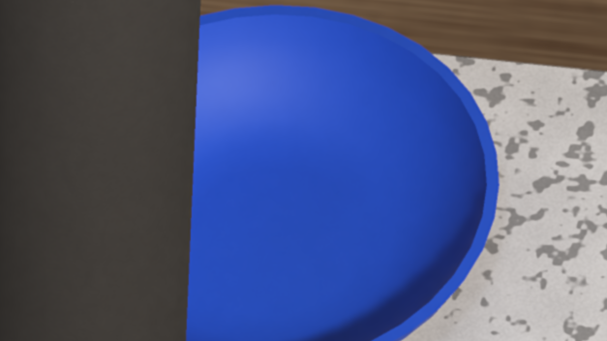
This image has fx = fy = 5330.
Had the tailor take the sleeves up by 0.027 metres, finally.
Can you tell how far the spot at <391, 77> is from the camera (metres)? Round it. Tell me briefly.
The depth of the spot at <391, 77> is 1.3 metres.
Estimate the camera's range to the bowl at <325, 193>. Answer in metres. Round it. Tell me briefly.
The scene depth at the bowl at <325, 193> is 1.3 metres.
